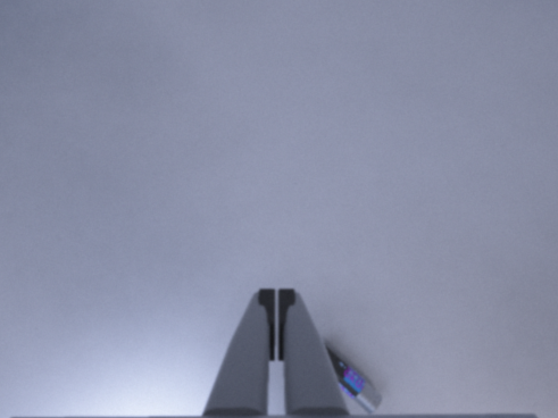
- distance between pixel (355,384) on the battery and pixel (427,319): 7 cm
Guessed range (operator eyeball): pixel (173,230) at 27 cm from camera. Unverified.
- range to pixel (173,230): 28 cm
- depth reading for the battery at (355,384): 23 cm
